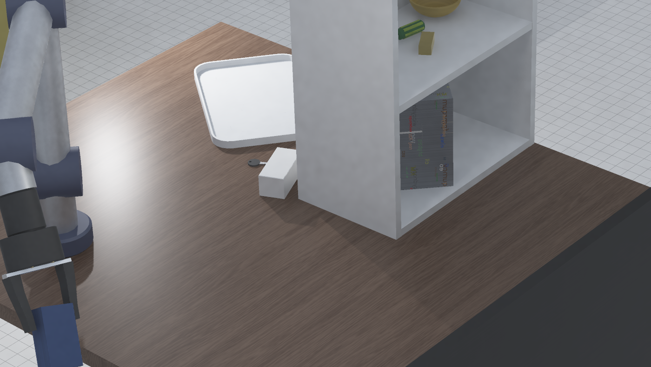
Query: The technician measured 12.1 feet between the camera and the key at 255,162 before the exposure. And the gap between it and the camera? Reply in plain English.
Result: The depth is 12.1 feet.
